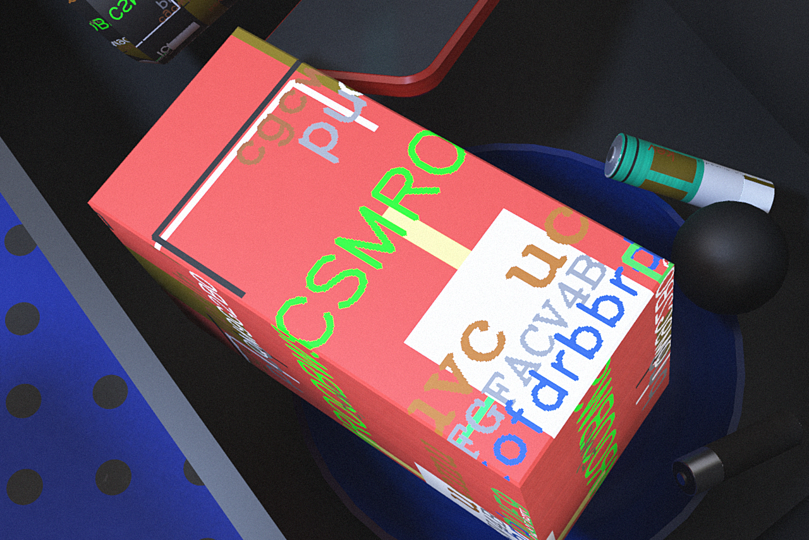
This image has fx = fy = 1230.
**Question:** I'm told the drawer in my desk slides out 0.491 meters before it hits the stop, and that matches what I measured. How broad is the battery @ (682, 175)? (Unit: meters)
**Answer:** around 0.018 meters

